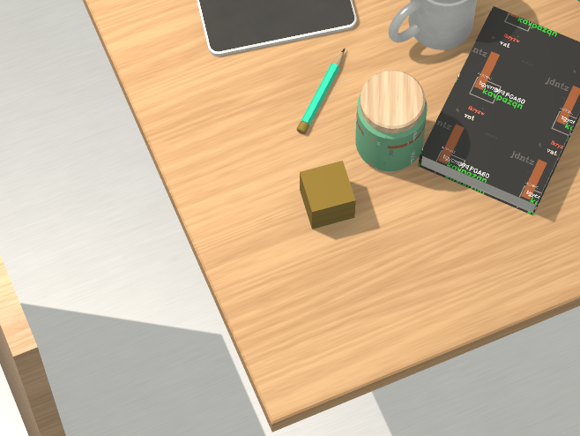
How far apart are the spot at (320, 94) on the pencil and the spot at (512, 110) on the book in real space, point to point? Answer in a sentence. I'd say 0.2 m.
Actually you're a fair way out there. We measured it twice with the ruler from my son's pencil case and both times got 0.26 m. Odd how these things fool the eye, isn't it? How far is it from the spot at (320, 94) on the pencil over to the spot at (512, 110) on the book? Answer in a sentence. It comes to 0.26 m.
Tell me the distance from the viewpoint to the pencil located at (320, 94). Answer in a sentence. The camera is 3.11 m from the pencil located at (320, 94).
